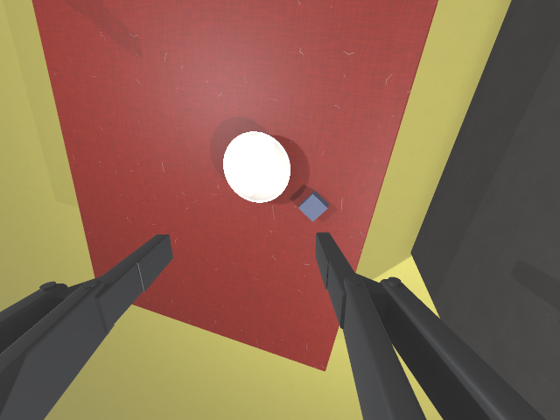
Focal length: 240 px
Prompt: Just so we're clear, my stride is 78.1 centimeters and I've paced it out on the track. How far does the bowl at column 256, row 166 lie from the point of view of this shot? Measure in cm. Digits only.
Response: 38.7

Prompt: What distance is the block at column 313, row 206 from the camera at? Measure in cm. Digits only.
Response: 36.8

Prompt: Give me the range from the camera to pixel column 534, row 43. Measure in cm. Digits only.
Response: 58

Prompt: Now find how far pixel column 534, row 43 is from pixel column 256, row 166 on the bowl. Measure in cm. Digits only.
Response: 76.2

